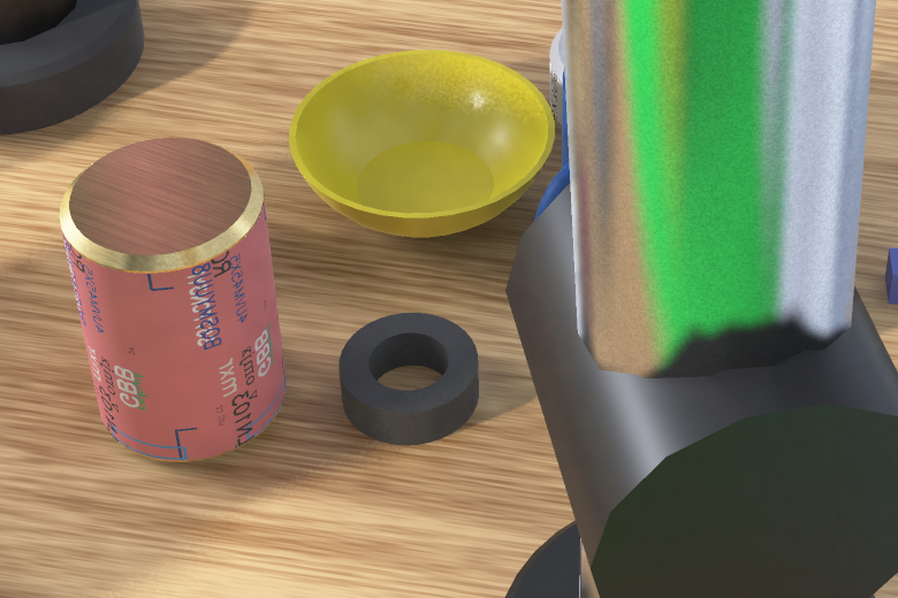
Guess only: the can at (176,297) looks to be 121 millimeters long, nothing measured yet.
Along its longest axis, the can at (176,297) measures 125 millimeters.
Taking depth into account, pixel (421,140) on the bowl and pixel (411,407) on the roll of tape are 182 millimeters apart.
